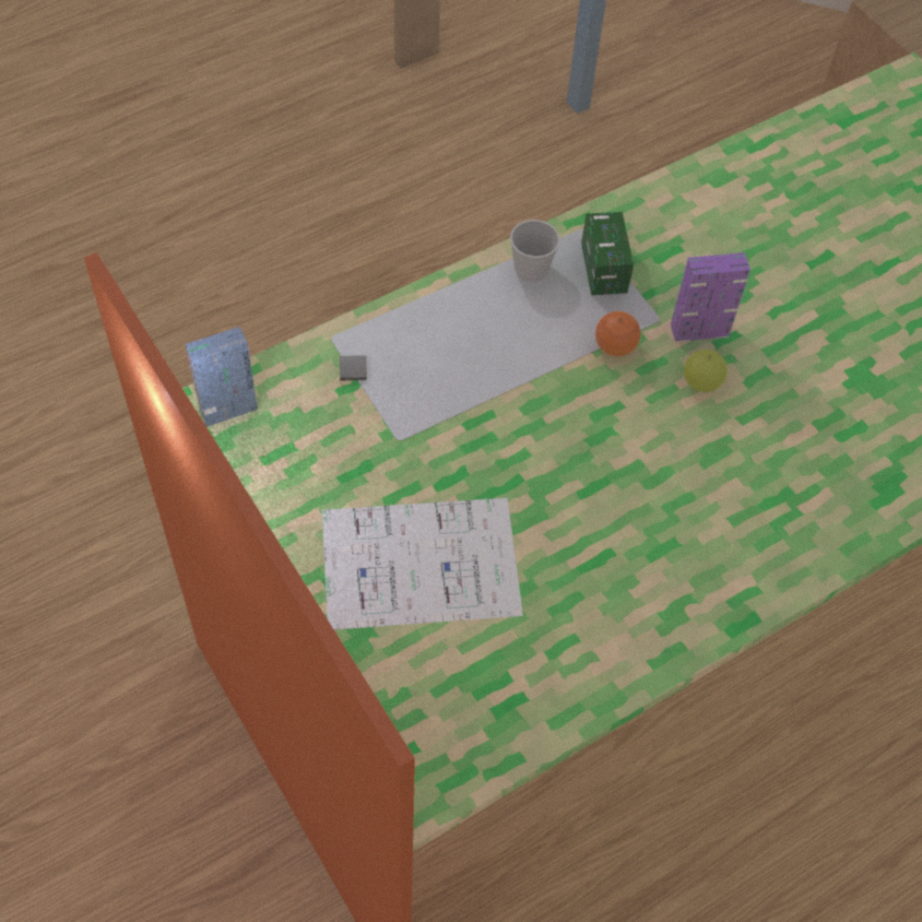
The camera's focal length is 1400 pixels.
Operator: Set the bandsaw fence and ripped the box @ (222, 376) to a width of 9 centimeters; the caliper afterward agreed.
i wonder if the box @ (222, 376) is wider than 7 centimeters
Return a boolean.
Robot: true
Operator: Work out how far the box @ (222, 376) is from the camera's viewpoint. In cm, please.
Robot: It's 213 centimeters away.
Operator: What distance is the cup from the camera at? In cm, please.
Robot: Depth: 241 centimeters.
